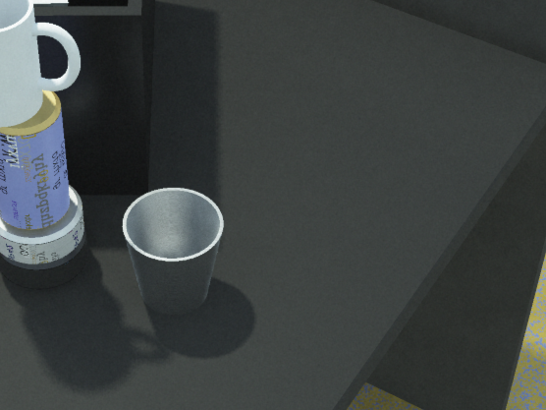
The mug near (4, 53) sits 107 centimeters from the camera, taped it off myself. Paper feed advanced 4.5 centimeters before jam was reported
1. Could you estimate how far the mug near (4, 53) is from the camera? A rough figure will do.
107 centimeters
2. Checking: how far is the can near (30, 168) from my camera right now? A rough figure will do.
about 114 centimeters
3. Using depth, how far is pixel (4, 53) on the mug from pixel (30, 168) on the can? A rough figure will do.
about 11 centimeters
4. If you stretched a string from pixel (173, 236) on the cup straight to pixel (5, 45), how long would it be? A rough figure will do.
about 25 centimeters
